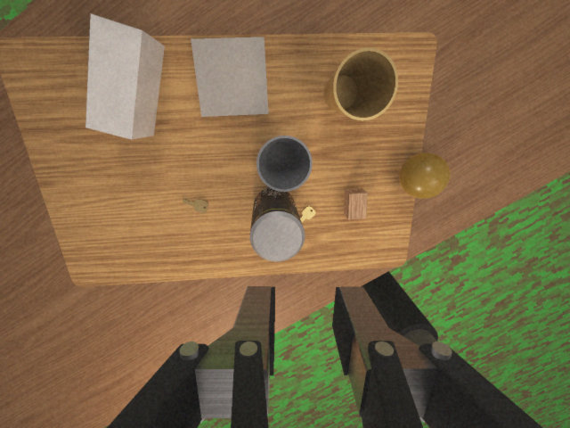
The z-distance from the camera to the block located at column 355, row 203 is 414 millimeters.
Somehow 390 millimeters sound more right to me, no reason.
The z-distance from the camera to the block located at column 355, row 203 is 414 millimeters.
